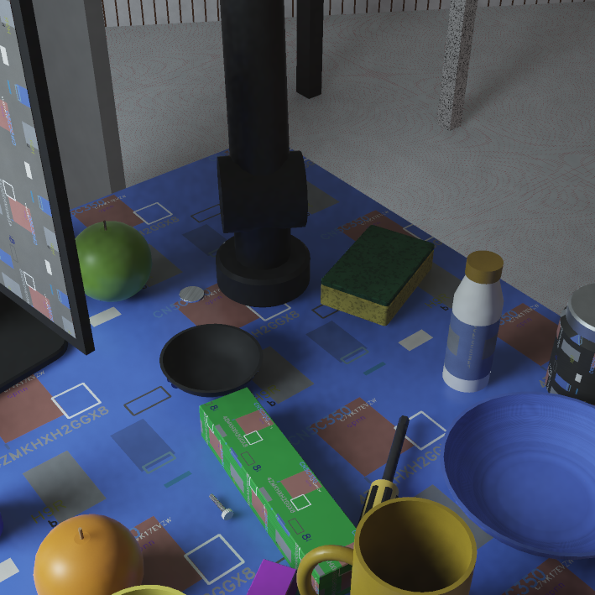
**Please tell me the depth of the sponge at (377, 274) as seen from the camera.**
93.6 centimeters

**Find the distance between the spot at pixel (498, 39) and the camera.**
360.5 centimeters

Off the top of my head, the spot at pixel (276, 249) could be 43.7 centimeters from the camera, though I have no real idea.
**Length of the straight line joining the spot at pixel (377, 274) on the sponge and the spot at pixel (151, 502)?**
33.2 centimeters

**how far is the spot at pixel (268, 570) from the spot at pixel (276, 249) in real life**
35.7 centimeters

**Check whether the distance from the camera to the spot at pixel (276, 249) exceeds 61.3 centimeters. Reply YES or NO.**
YES

